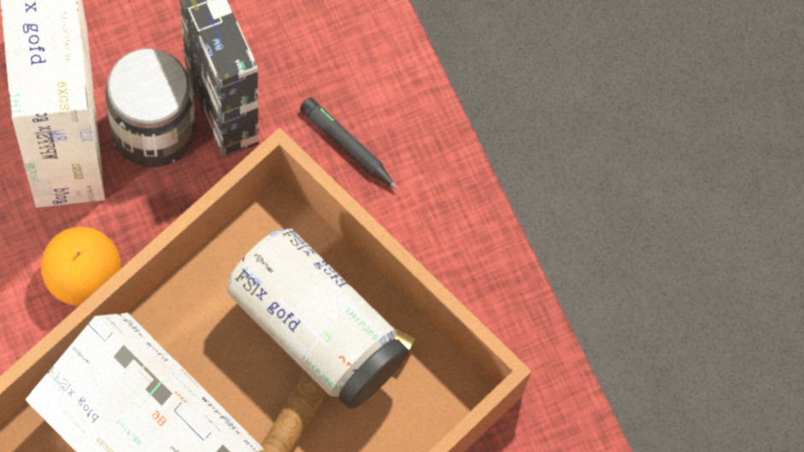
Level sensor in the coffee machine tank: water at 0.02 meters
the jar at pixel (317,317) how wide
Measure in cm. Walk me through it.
Distance ~ 198.6 cm
Endpoints: (285, 349), (348, 285)
Size in the image = sqrt((348 - 285)**2 + (349 - 285)**2) = 90 px
Focal length ~ 2410 px
True size = distance * size in the image / focal length = 198.6 * 90 / 2410 = 7.4 cm
